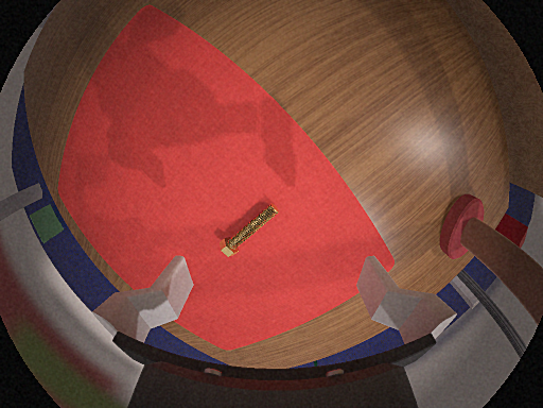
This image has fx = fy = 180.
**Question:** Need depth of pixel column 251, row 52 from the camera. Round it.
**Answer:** 4 inches

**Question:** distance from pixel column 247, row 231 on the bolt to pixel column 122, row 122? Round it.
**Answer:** 7 inches

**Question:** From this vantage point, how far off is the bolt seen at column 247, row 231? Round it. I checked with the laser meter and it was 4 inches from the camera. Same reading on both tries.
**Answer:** 4 inches

